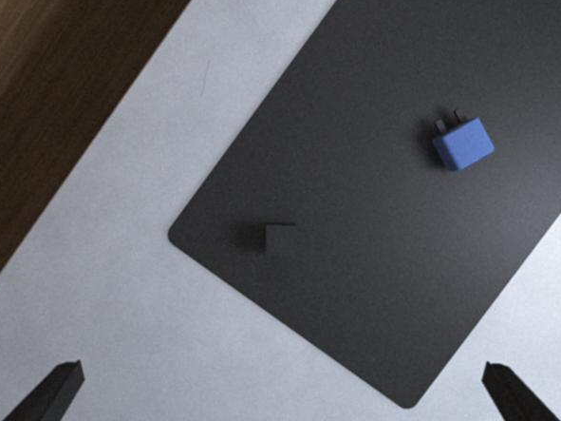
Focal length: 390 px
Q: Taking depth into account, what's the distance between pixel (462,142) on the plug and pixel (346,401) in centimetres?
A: 28.4 cm
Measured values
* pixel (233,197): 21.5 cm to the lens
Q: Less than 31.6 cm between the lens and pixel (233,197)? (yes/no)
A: Yes
